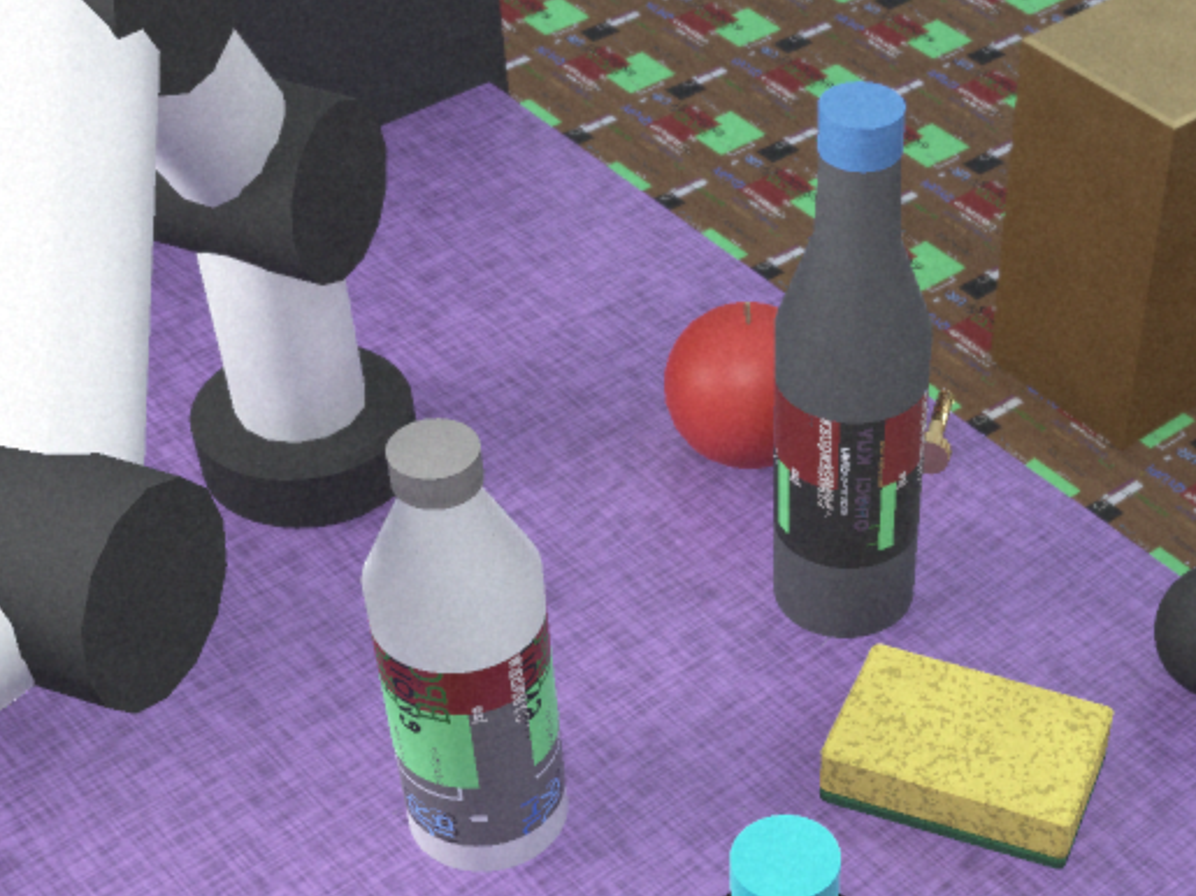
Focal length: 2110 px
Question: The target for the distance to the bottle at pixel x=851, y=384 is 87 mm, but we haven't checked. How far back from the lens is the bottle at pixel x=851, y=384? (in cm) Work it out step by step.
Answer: Actual size ≈ 5.8 cm
Edge pixels: (774, 359), (930, 359)
Apparent size = 930 - 774 = 156 px
Depth = focal length × actual size / apparent size = 2110 × 5.8 / 156 = 78.4 cm
